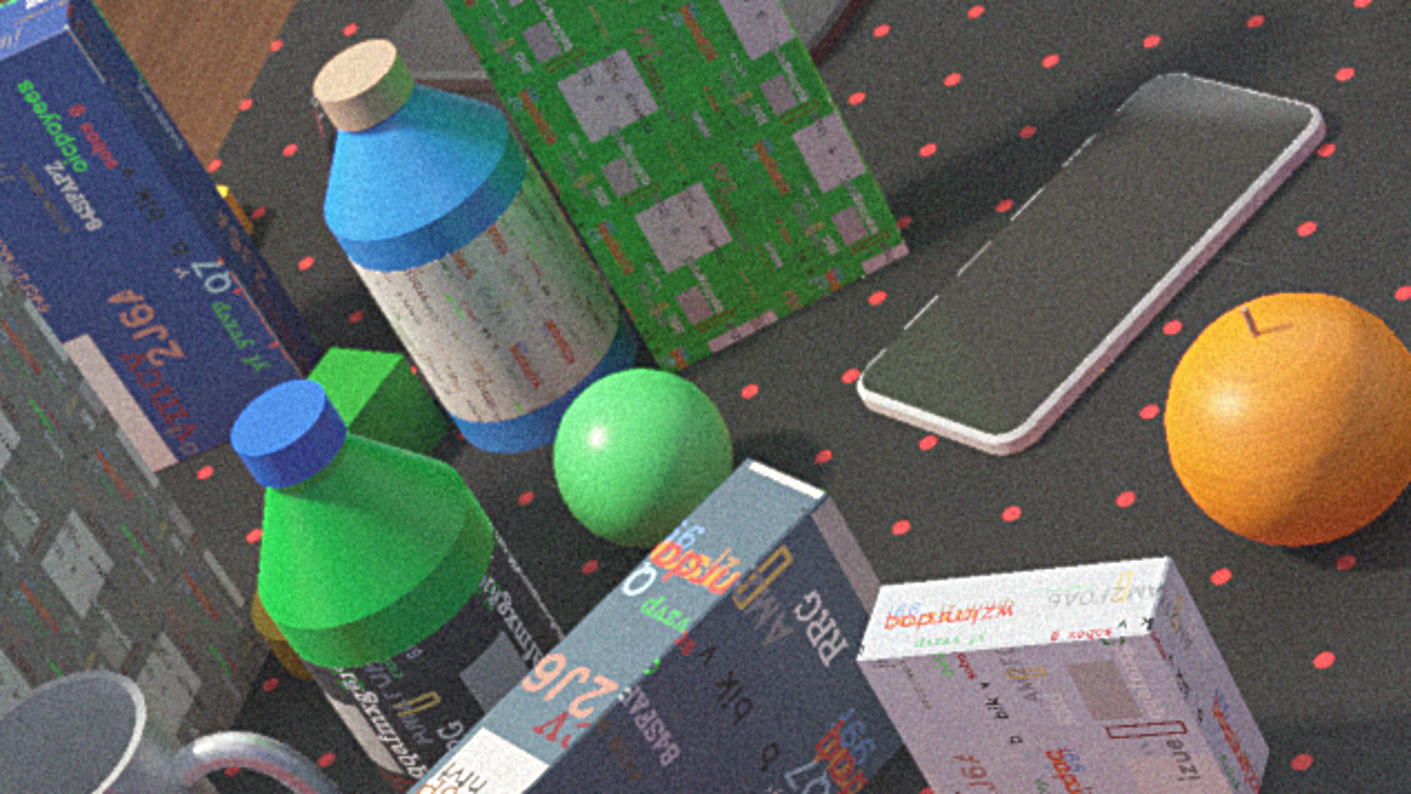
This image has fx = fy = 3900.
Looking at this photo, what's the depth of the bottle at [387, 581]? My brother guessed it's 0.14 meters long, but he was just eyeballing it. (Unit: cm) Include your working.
Physical size: about 11.3 cm
Edge pixels: (258, 397), (485, 715)
Apparent size = sqrt((485 - 258)^2 + (715 - 397)^2) = 391 px
Depth = focal length * physical size / apparent size = 3900 * 11.3 / 391 = 112.7 cm
